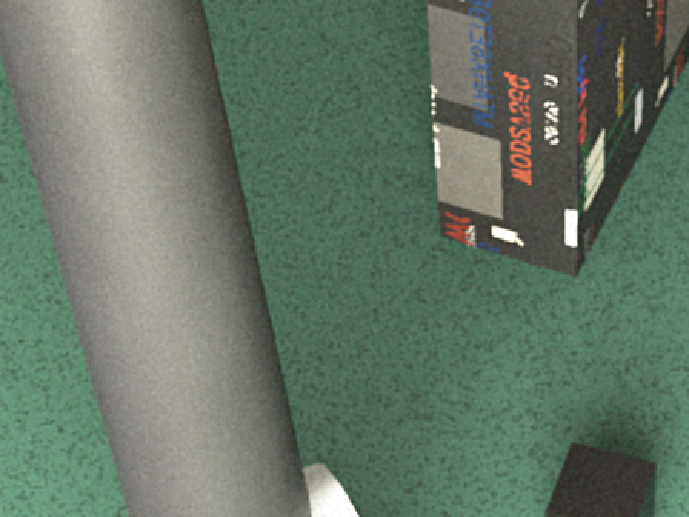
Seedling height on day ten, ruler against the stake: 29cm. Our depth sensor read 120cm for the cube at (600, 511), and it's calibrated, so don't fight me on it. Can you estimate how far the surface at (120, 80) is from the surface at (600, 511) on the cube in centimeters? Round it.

42cm.

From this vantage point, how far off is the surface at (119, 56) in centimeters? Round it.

85cm.

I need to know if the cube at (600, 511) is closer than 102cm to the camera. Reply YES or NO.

NO.

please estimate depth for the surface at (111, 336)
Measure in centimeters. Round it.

93cm.

